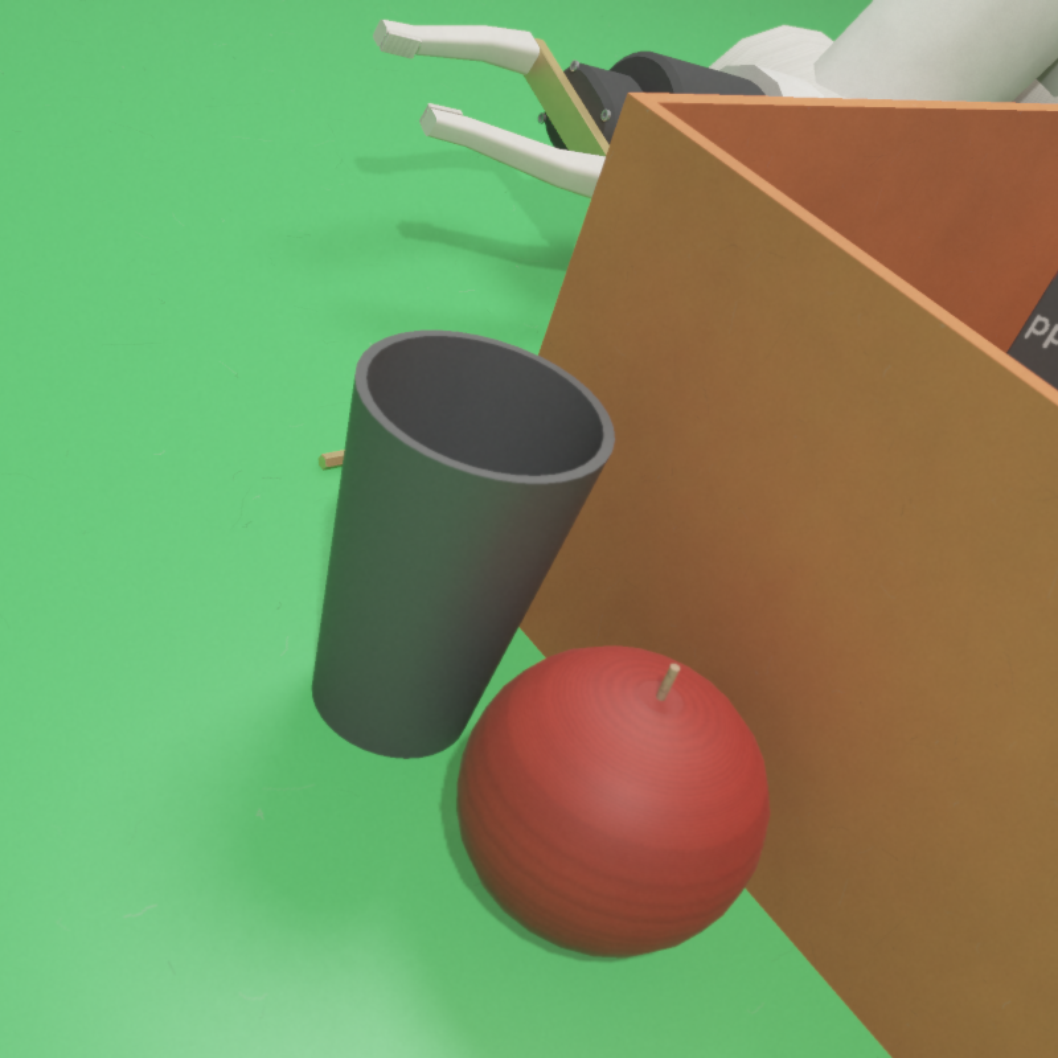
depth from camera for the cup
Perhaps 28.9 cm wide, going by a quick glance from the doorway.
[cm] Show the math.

True size ≈ 5.8 cm
Endpoints: (334, 532), (551, 562)
Apparent size = √((551 - 334)² + (562 - 532)²) = 219 px
Focal length ≈ 1420 px
Depth = focal length · true size / apparent size = 1420 · 5.8 / 219 = 37.6 cm
